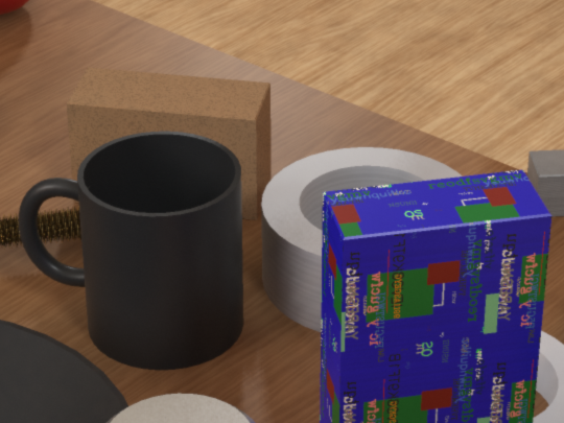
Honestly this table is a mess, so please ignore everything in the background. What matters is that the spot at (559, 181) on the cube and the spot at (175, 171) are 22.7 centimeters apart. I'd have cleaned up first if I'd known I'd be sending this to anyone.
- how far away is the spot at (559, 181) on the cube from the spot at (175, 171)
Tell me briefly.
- 22.7 centimeters, as you mentioned.
